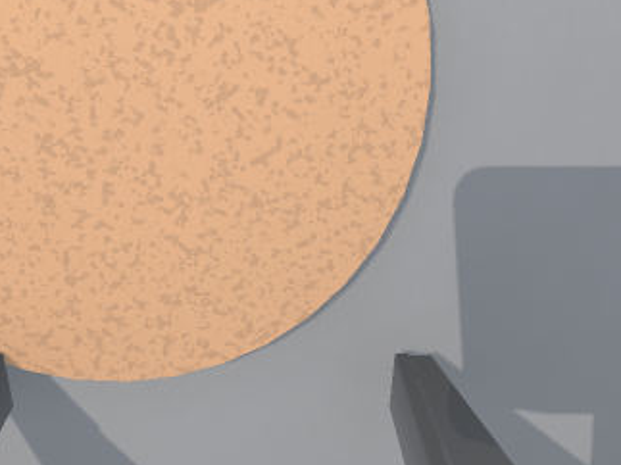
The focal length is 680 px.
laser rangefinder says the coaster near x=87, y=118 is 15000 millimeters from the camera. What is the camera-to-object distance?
That 15000 millimeters doesn't fit this picture. I'd estimate 94 millimeters.
